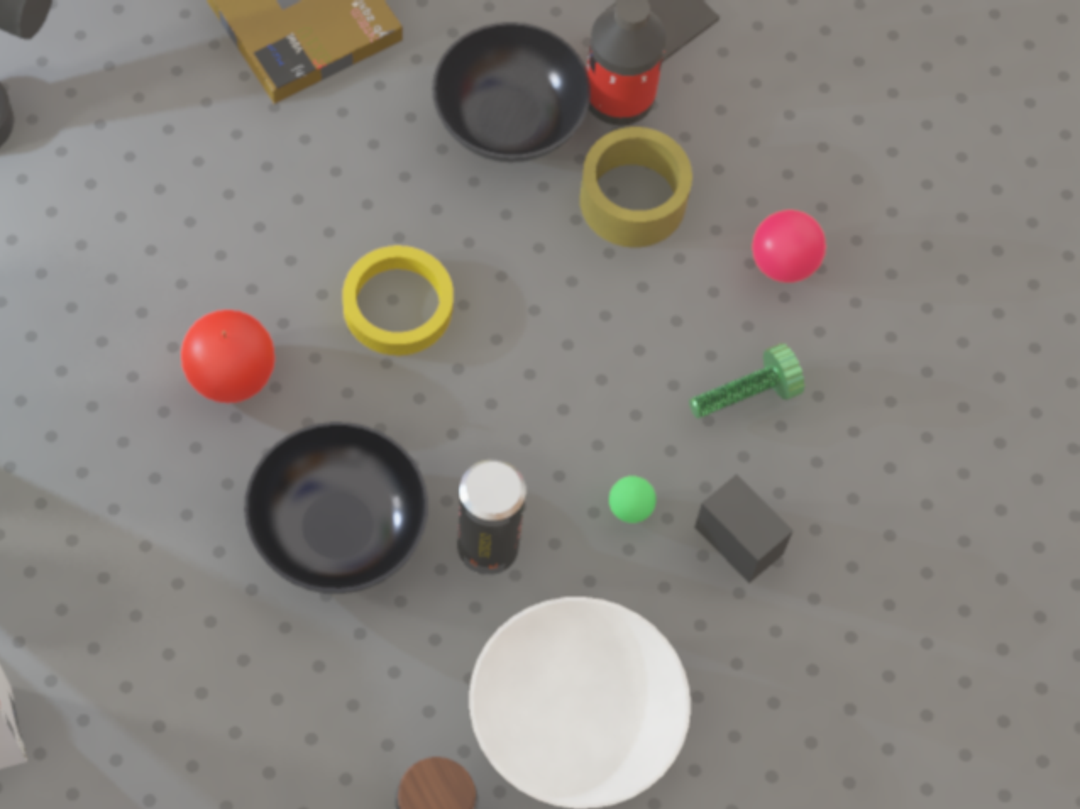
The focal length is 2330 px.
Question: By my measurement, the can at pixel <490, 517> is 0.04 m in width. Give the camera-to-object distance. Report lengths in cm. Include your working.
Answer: Real size = 4.0 cm (as stated)
Endpoints: (459, 514), (521, 520)
Size in pixels = √((521 - 459)² + (520 - 514)²) = 62 px
Depth = focal length × real size / size in pixels = 2330 × 4.0 / 62 = 150.3 cm
